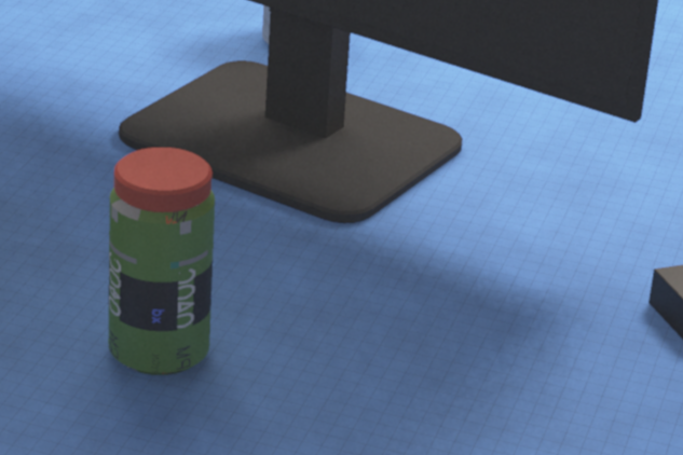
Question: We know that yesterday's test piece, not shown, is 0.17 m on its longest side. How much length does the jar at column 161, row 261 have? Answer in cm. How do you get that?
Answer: Depth ≈ 127.7 cm
Edge pixels: (160, 374), (162, 148)
Apparent size = √((162 - 160)² + (374 - 148)²) = 226 px
Focal length ≈ 2100 px
Actual size = depth × apparent size / focal length = 127.7 × 226 / 2100 = 13.7 cm
